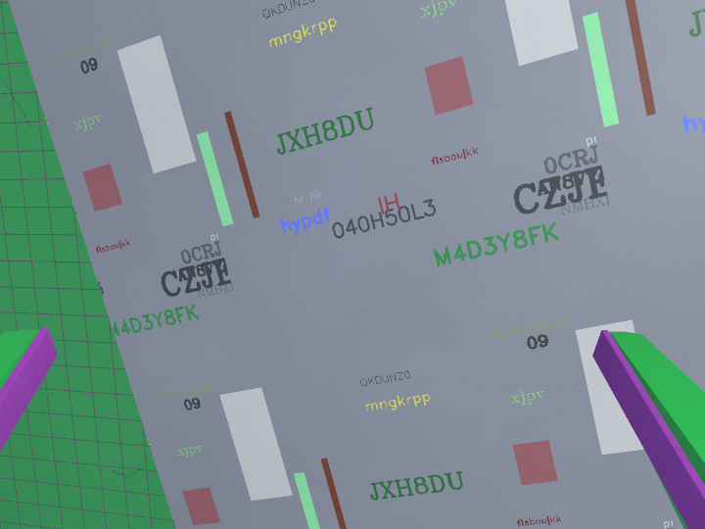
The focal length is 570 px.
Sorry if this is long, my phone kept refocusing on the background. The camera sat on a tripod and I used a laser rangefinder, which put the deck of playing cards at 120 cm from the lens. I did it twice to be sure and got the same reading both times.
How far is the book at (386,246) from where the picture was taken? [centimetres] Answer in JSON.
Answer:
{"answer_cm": 13.1}
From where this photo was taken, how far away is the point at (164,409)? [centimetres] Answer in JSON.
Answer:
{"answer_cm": 15}
